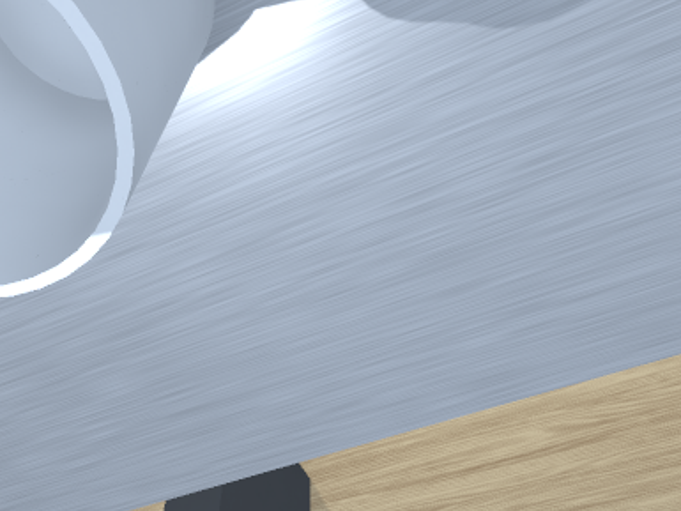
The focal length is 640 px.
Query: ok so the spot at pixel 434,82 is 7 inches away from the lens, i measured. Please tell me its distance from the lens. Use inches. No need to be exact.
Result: The depth is 7 inches.
